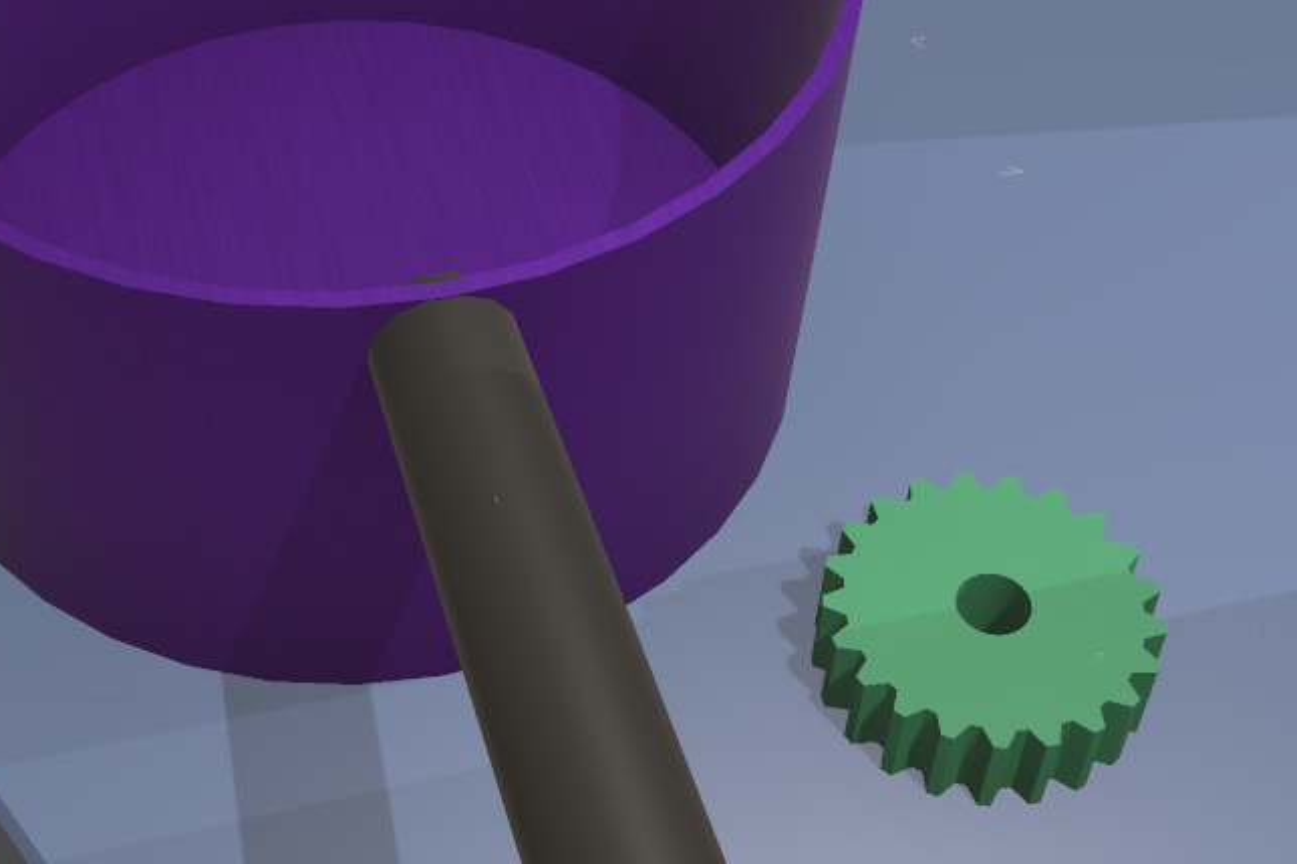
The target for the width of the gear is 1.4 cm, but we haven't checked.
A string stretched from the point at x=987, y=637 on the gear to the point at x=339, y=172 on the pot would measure 16.1 cm.
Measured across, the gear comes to 5.4 cm.
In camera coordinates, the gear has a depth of 41 cm.
